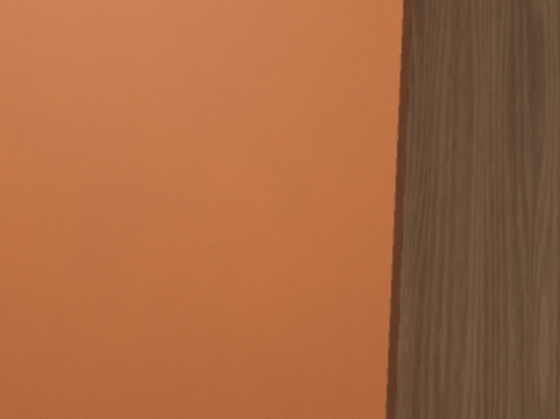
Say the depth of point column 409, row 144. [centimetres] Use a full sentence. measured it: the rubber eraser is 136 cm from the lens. Relative to the camera, point column 409, row 144 sits at a depth of 111 cm.
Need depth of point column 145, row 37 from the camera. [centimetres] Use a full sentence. Measured from the camera, point column 145, row 37 is 19 cm away.
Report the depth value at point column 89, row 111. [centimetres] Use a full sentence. The distance from the camera to point column 89, row 111 is 18.9 cm.
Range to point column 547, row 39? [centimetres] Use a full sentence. Along the camera's viewing axis, point column 547, row 39 is 110.1 cm out.
